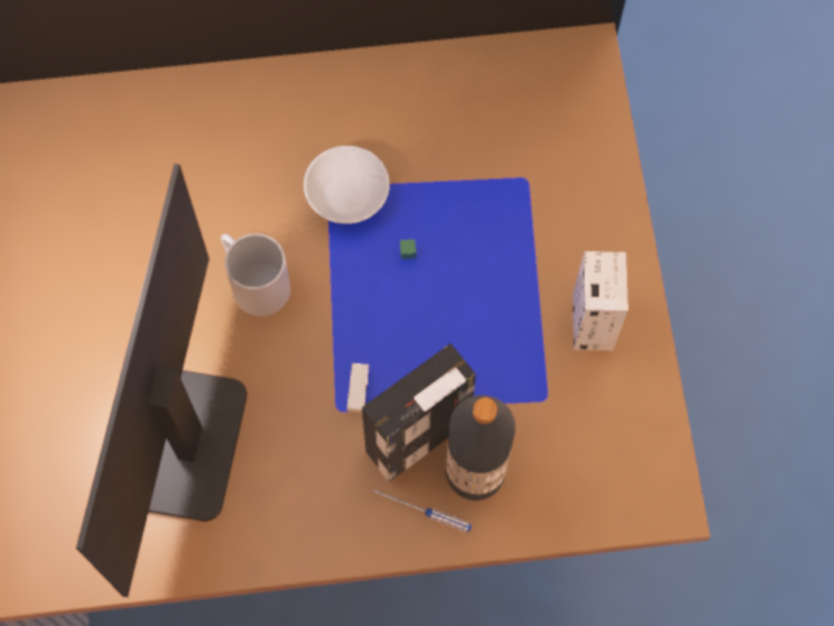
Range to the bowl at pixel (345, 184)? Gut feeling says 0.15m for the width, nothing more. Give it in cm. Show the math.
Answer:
Actual span ≈ 13.2 cm
Opposite edges: (304, 184), (388, 184)
Span in pixels = 388 − 304 = 84 px
Focal length ≈ 1530 px
Depth = focal length × actual span ÷ span in pixels = 1530 × 13.2 ÷ 84 = 240.4 cm
